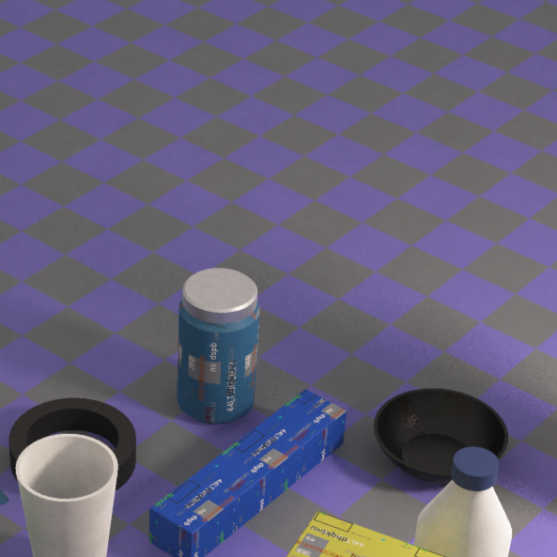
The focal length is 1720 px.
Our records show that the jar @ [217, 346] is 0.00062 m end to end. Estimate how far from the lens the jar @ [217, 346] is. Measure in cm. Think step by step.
0.00062 m can't be right, so I'll go by the picture.
True size ≈ 13.2 cm
Edges: (216, 423), (220, 268)
Size in pixels = sqrt((220 - 216)^2 + (423 - 268)^2) = 155 px
Depth = focal length * true size / size in pixels = 1720 * 13.2 / 155 = 146.5 cm
